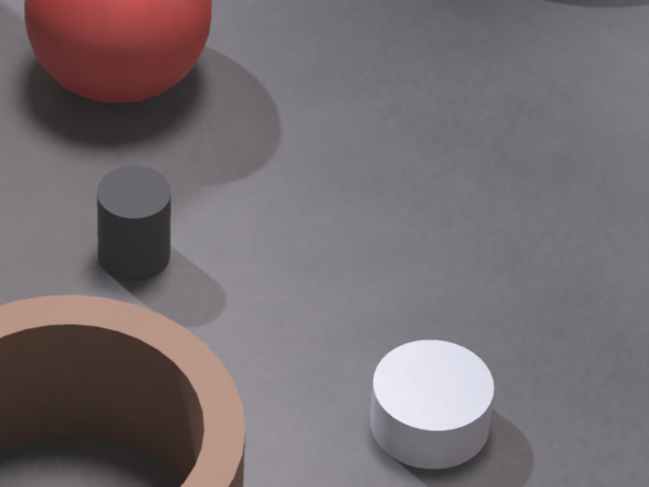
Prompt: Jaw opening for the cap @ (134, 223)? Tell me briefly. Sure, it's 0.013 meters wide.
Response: I'll go with the given 0.013 meters.

